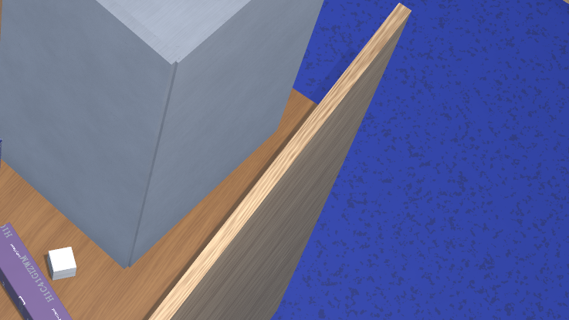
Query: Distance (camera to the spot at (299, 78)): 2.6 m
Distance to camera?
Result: 2.6 m
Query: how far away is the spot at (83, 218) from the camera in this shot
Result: 1.76 m
